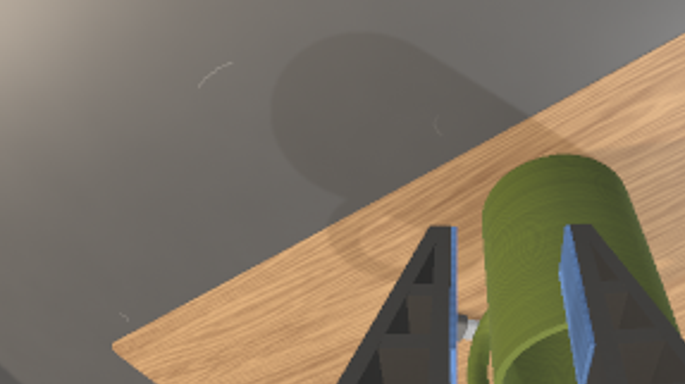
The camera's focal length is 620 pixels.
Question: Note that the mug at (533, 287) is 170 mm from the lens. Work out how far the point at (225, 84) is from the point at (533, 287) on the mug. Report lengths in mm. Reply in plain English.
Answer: Measured point to point, the point at (533, 287) on the mug and the point at (225, 84) are 125 mm apart.

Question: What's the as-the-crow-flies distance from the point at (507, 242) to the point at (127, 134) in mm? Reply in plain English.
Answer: The 3D distance between the point at (507, 242) and the point at (127, 134) comes to 149 mm.

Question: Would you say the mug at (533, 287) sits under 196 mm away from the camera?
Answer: yes

